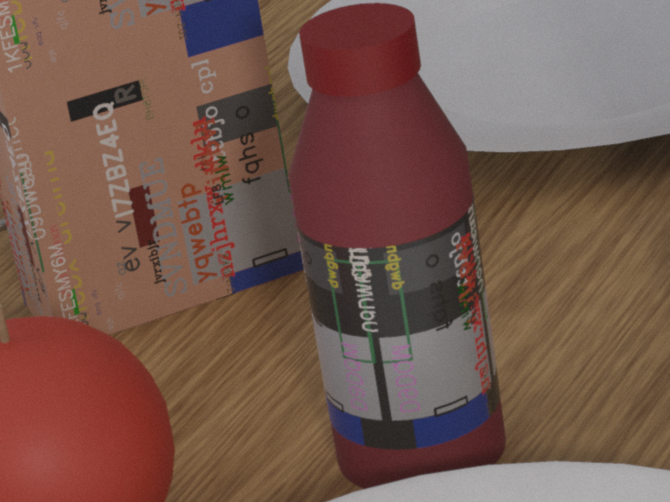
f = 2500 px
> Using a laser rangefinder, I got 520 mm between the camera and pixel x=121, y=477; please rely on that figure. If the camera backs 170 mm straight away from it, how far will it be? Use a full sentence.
Going by the figure you gave, it's 690 mm.
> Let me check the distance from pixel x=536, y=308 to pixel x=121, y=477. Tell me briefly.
Straight-line distance, pixel x=536, y=308 to pixel x=121, y=477: 145 mm.
